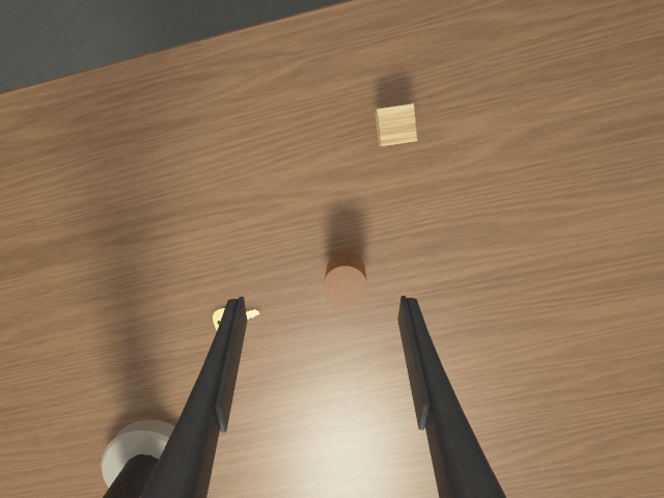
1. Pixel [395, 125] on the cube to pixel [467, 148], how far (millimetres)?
They're about 71 millimetres apart.
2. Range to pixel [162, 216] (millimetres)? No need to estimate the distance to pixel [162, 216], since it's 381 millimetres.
381 millimetres, going by the figure you gave.
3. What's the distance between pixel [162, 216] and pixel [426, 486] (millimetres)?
363 millimetres
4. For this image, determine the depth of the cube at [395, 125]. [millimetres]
Depth: 330 millimetres.
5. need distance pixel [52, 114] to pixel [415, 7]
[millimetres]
311 millimetres
